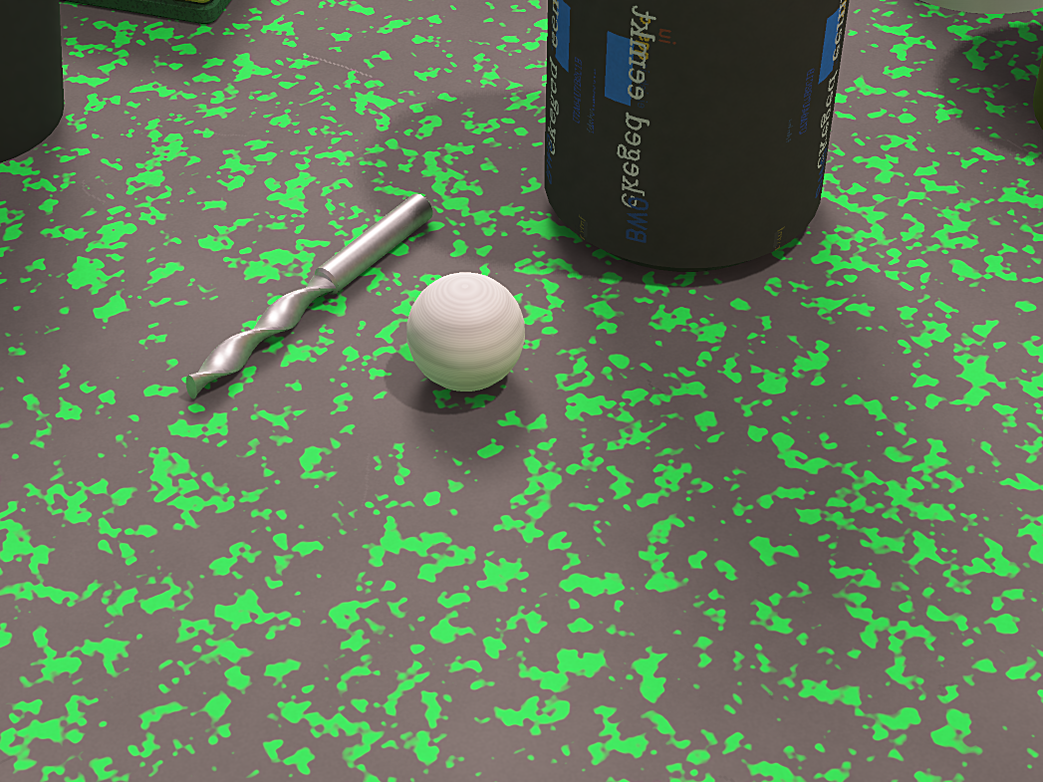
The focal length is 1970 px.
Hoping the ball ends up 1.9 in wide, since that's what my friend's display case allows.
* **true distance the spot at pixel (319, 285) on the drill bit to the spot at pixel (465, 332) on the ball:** 2 in
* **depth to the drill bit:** 17.6 in
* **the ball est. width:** 1 in
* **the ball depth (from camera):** 16.2 in
